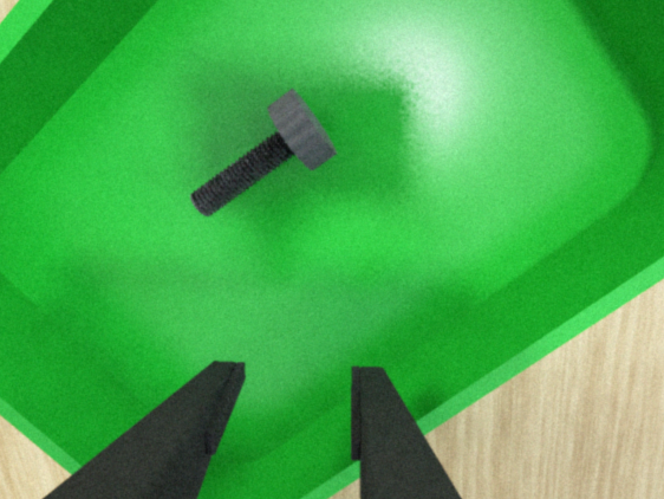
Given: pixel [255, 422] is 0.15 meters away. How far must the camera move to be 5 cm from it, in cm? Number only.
10

